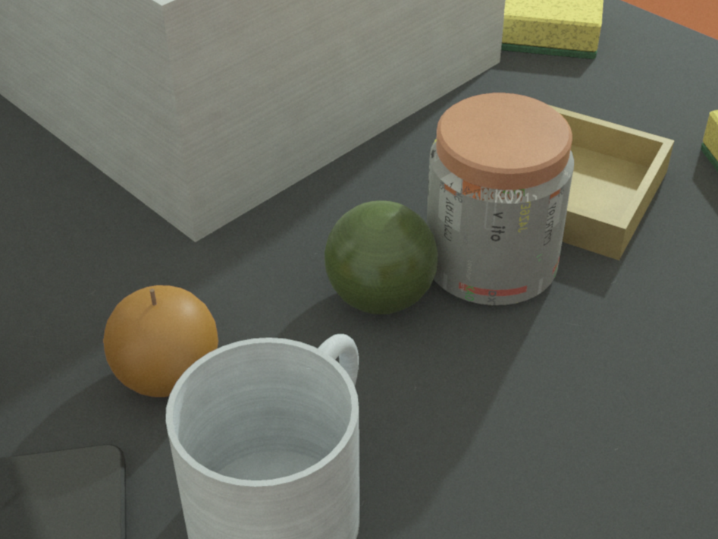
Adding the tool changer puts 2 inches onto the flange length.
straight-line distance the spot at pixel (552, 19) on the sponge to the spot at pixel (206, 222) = 12.8 inches
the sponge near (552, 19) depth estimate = 34 inches
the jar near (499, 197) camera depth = 24.3 inches
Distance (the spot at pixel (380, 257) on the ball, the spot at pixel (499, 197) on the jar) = 2.9 inches
